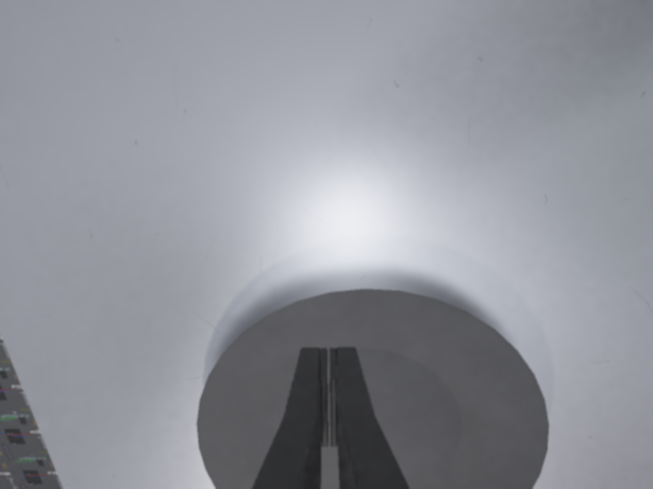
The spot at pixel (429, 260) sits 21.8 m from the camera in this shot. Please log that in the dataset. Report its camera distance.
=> Roughly 21.8 centimetres. The 21.8 m figure must have the wrong number or unit.
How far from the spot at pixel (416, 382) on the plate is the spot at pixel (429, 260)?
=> Around 9.8 centimetres
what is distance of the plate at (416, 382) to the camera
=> Around 24.1 centimetres
